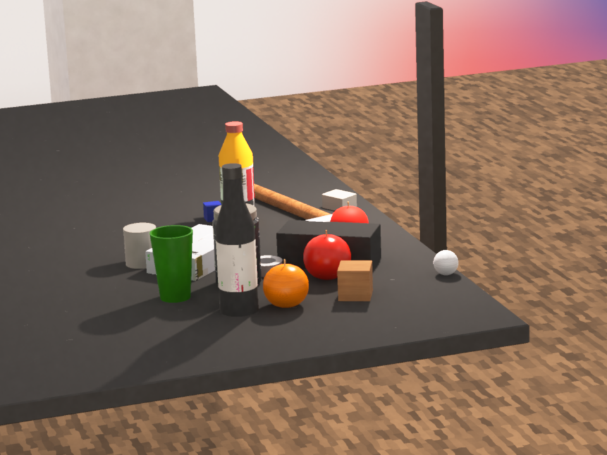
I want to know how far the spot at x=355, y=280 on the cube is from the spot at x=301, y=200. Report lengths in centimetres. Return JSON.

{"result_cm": 57}

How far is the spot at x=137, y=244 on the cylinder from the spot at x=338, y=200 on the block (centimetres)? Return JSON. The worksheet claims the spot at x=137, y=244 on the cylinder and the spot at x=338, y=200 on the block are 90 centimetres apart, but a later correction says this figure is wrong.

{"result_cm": 44}

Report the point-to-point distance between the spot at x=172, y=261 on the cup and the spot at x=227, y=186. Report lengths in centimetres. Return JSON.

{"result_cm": 17}

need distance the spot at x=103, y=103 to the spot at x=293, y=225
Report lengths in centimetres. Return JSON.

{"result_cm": 127}

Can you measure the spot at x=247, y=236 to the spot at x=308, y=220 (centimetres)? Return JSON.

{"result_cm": 30}

